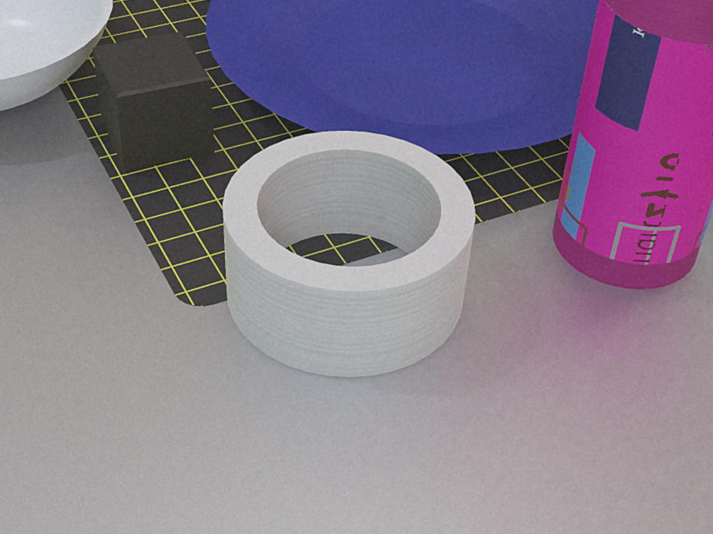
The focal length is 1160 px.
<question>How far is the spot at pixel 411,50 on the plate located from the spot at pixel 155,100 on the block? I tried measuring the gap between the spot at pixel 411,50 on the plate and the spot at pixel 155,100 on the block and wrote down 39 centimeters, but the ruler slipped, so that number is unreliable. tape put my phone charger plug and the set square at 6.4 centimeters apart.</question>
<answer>Straight line: 17.1 centimeters.</answer>
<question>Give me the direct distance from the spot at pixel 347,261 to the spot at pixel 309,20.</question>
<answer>Around 20.3 centimeters.</answer>
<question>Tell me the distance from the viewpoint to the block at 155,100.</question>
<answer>Estimated at 54.1 centimeters.</answer>
